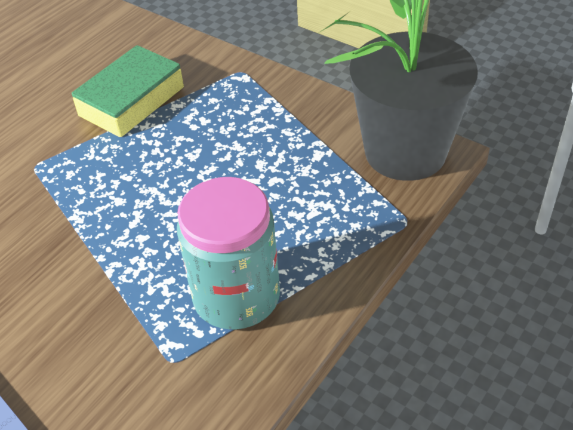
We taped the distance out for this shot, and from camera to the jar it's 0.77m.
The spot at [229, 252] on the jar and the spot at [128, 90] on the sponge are 0.42m apart.
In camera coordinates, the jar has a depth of 0.77m.
